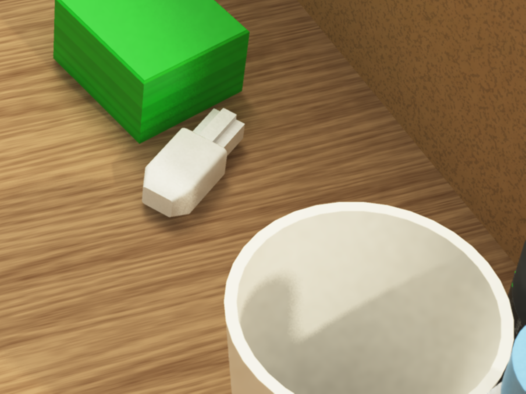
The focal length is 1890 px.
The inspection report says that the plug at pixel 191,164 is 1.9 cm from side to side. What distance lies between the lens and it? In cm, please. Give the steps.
Actual size = 1.9 cm (as stated)
Edges: (170, 141), (216, 182)
Size in the image = sqrt((216 - 170)^2 + (182 - 141)^2) = 62 px
Distance from the camera = focal length * actual size / size in the image = 1890 * 1.9 / 62 = 57.9 cm
